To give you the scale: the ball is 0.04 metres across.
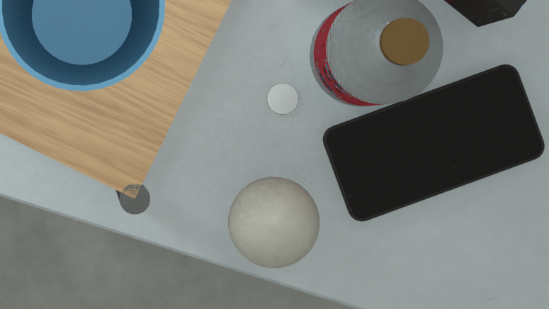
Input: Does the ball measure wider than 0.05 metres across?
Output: no
